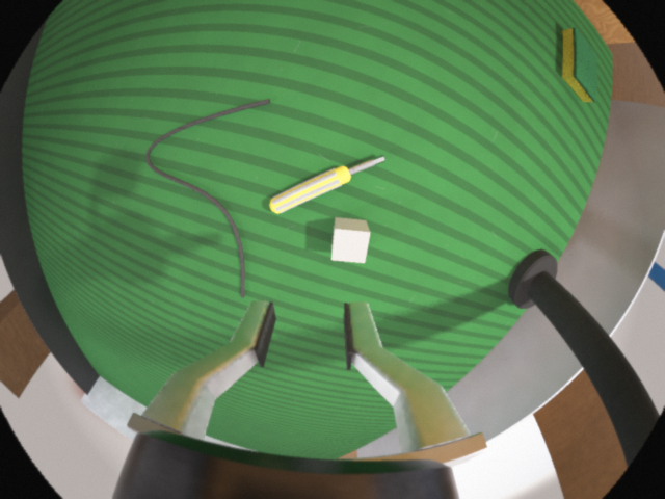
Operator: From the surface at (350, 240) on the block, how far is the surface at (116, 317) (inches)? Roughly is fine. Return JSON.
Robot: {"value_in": 19}
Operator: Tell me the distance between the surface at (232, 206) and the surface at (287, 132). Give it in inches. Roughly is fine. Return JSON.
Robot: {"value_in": 3}
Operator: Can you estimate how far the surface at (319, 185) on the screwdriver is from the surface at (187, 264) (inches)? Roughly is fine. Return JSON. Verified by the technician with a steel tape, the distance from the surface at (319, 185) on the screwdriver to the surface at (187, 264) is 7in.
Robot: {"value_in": 7}
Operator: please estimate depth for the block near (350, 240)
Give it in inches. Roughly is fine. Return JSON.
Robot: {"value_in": 7}
